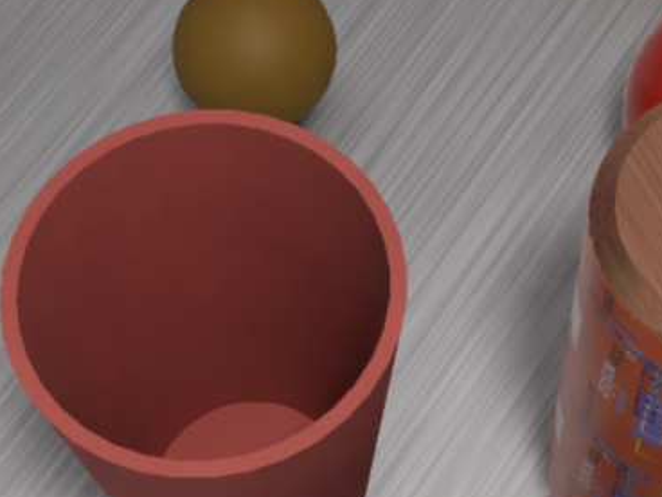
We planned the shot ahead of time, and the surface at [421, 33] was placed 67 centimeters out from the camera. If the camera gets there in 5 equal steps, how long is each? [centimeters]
That comes to 13.4 centimeters.

